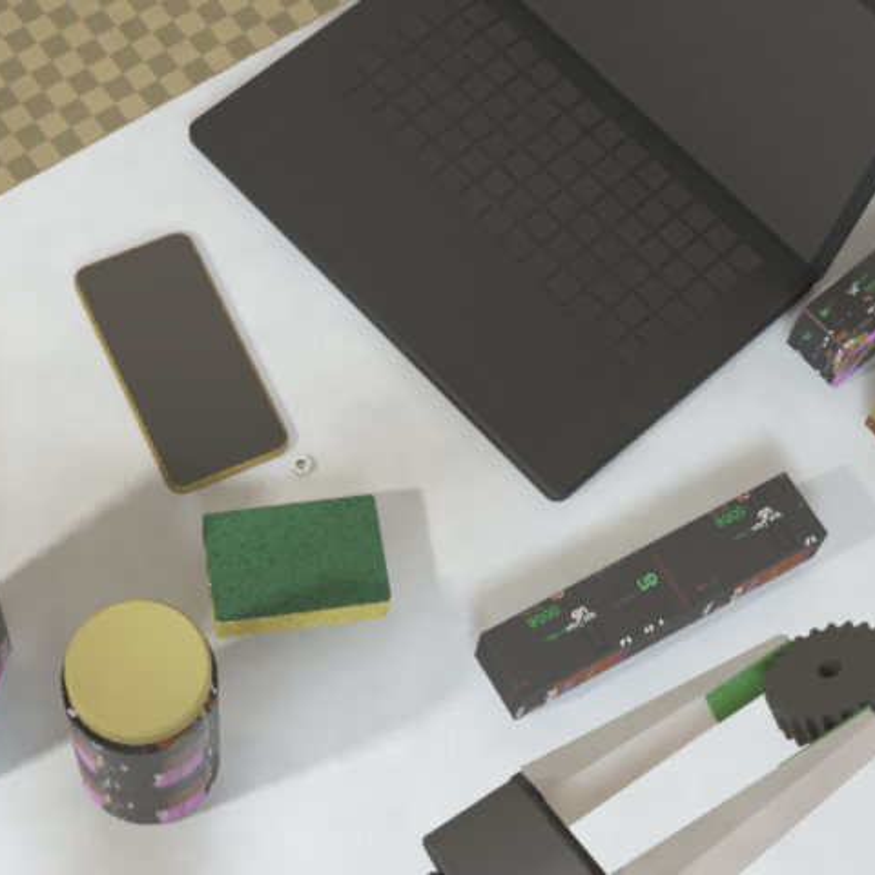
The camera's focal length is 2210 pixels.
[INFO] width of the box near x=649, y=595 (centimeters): 4.8
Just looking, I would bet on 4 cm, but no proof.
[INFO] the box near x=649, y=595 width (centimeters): 4.8
